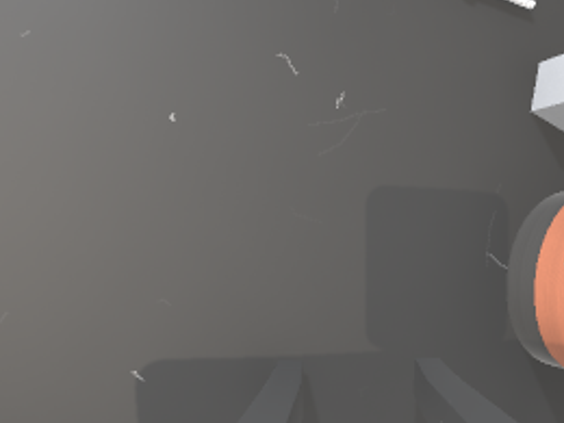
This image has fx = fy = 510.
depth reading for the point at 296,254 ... 0.145 m
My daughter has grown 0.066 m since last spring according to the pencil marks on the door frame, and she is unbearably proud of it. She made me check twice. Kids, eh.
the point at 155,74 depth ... 0.137 m
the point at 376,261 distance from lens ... 0.152 m
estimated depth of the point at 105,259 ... 0.132 m
